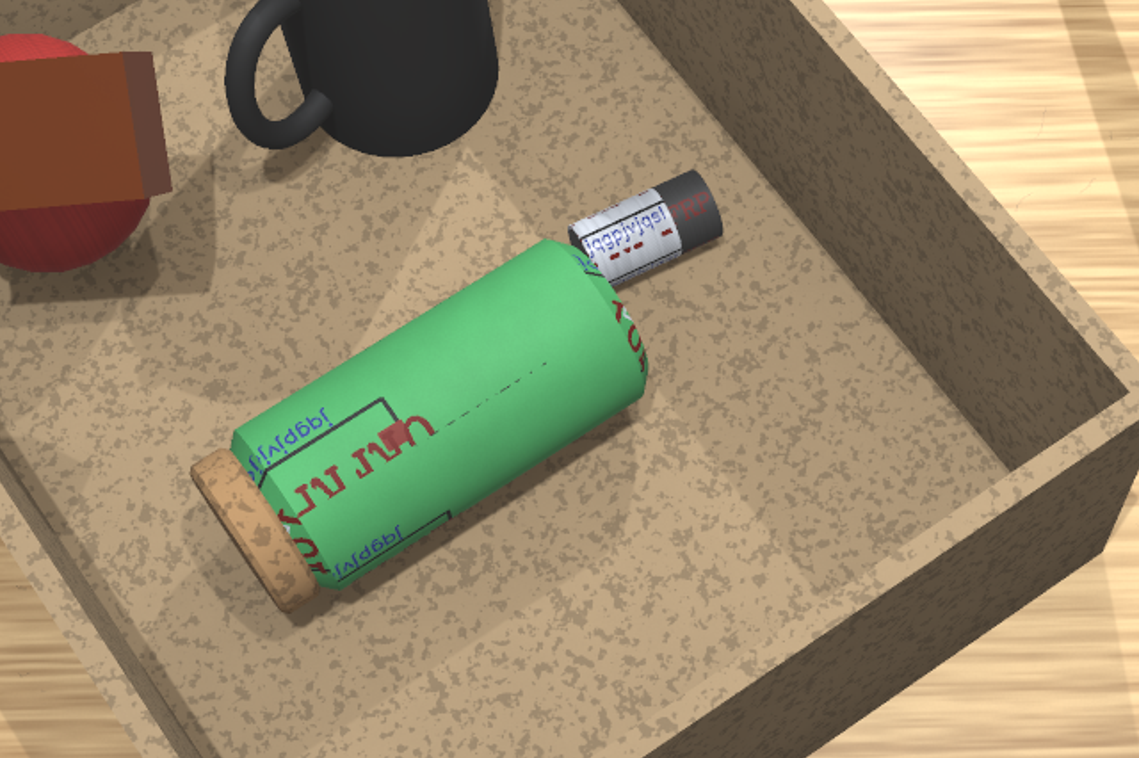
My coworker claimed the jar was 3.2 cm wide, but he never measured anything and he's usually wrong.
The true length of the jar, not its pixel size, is 14.8 cm.
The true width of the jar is 6.2 cm.
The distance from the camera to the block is 65.6 cm.
